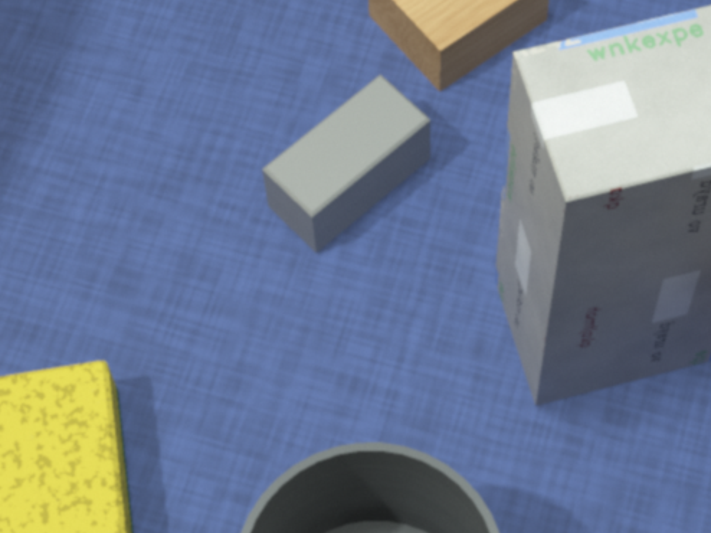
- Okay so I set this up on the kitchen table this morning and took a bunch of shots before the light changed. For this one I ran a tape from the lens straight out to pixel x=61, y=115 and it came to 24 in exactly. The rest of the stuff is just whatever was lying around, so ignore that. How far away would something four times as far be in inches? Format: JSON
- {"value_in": 96}
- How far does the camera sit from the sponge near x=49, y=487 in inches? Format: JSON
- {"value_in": 20.8}
